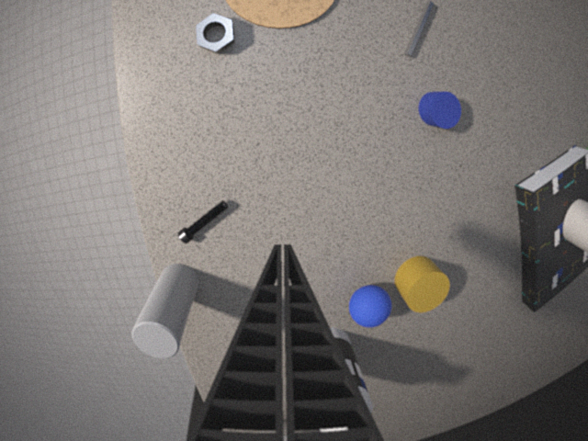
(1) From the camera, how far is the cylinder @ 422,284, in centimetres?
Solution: ~25.1cm.
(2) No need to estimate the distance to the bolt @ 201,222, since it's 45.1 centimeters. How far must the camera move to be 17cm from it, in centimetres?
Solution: 28.1cm.
